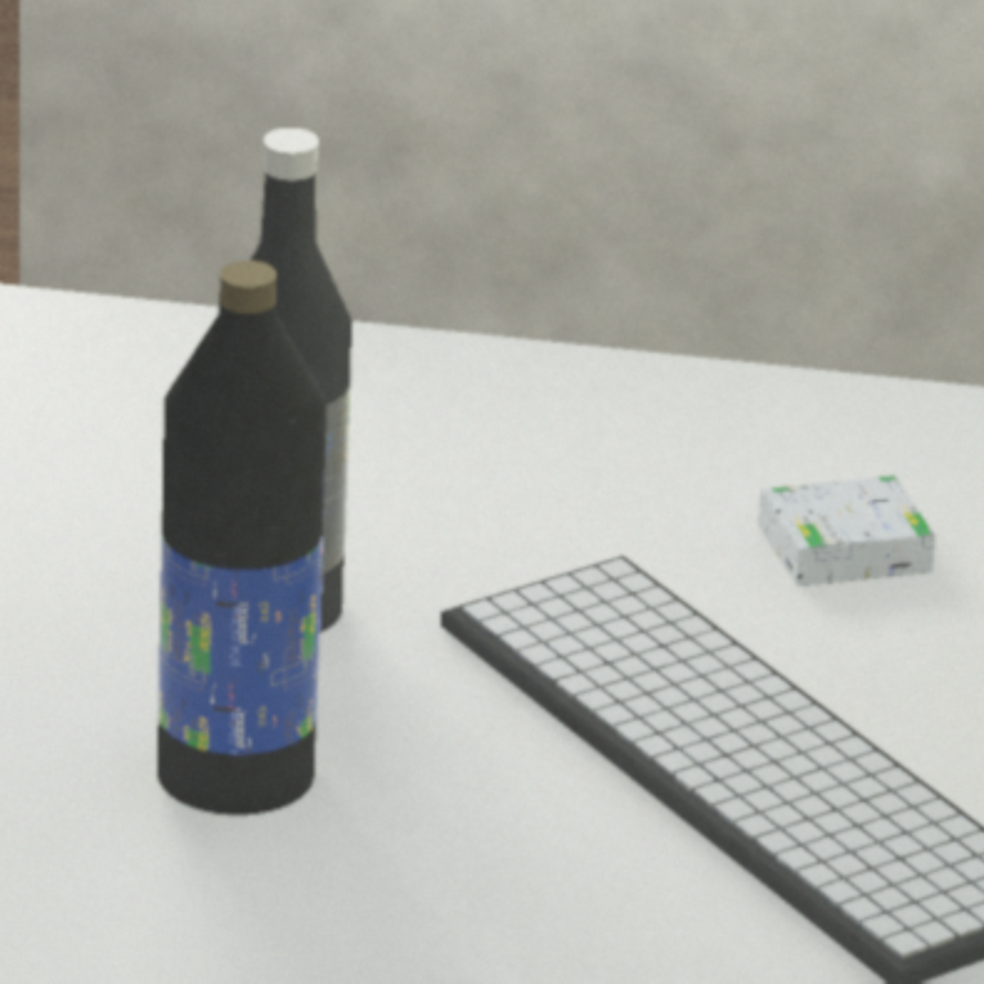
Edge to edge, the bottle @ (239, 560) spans 0.09 meters.
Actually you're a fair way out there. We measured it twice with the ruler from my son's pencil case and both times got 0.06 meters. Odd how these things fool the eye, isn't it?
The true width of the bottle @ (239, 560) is 0.06 meters.
